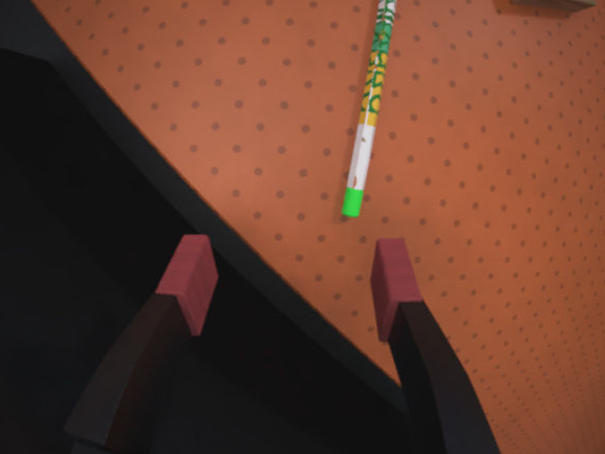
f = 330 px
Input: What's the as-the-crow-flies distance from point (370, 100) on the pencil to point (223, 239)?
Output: 27.4 inches
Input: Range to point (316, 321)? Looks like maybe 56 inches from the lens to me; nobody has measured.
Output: That's 34.3 inches.
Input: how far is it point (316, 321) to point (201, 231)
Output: Straight line: 15.3 inches.
